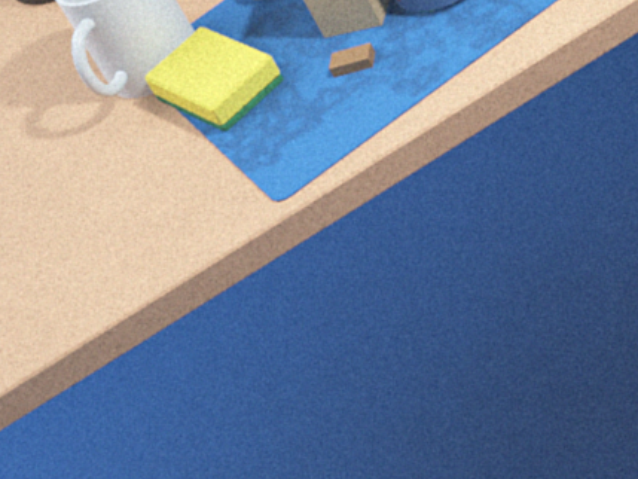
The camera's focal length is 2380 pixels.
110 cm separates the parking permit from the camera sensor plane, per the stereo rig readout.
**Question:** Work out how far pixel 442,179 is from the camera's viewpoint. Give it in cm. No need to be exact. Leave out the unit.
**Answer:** 299

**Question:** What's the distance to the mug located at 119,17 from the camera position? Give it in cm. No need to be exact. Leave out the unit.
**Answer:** 178

